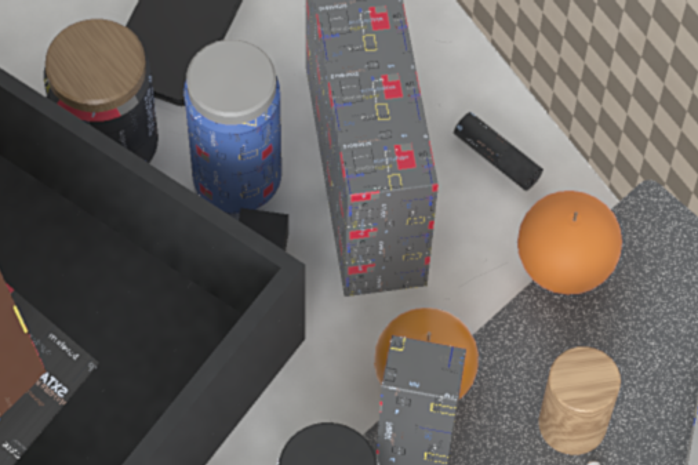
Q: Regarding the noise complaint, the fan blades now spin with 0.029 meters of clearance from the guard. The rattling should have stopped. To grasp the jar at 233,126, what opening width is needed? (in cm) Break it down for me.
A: Distance from the camera ≈ 157.6 cm
Edge pixels: (188, 129), (281, 124)
Size in pixels = sqrt((281 - 188)^2 + (129 - 124)^2) = 93 px
Focal length ≈ 2290 px
Physical size = distance from the camera * size in pixels / focal length = 157.6 * 93 / 2290 = 6.4 cm
